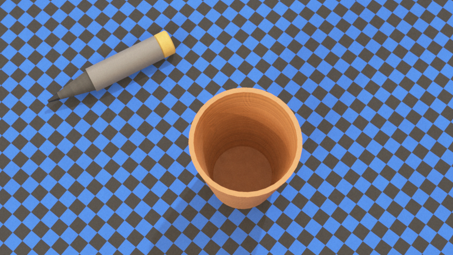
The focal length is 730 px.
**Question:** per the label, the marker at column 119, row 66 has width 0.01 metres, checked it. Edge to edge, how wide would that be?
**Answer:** Based on your figure, 0.01 metres.

